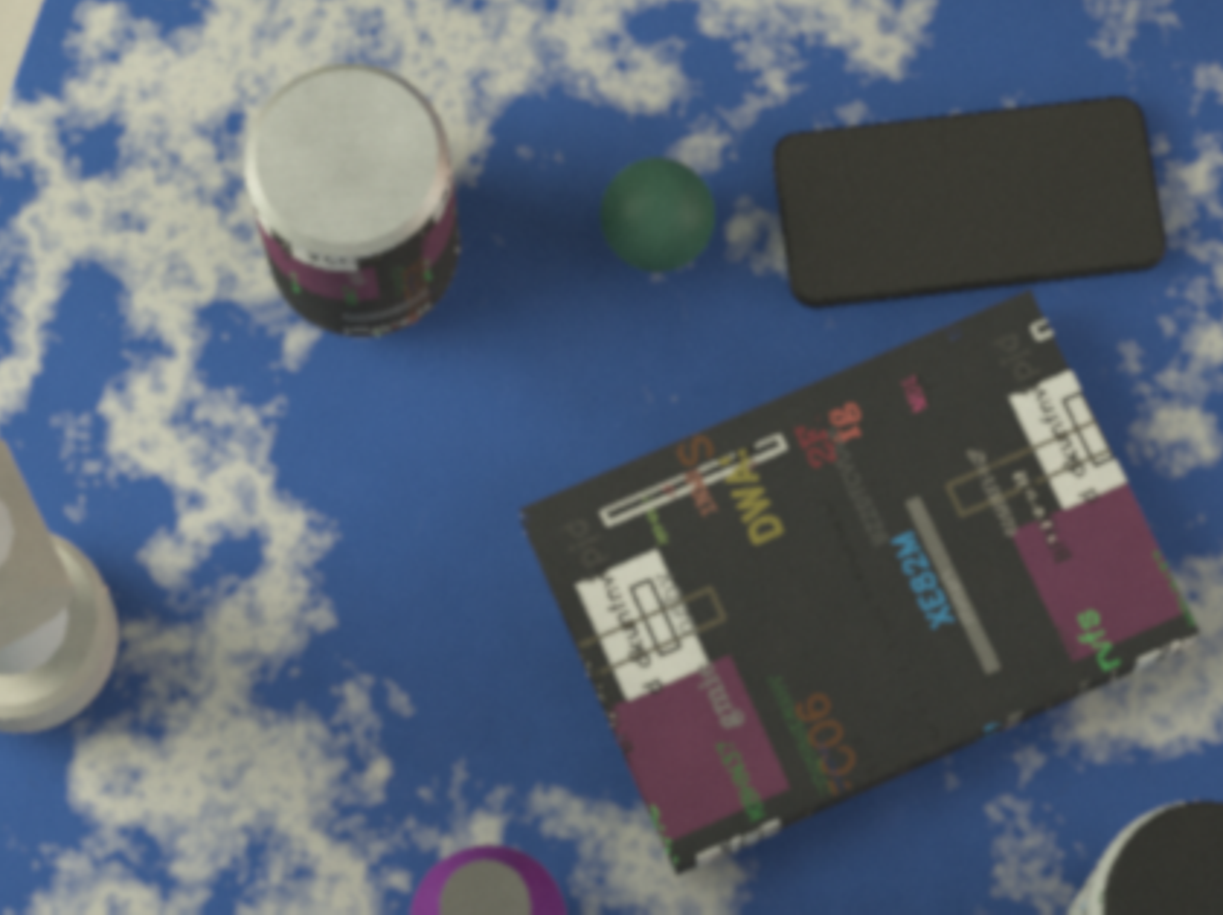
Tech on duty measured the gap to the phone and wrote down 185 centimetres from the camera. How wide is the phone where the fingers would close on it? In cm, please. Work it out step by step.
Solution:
Distance = 185.0 cm (from the question)
Edges: (959, 116), (979, 289)
Size in pixels = sqrt((979 - 959)^2 + (289 - 116)^2) = 174 px
Focal length: about 4140 px
True size = distance * size in pixels / focal length = 185.0 * 174 / 4140 = 7.8 cm
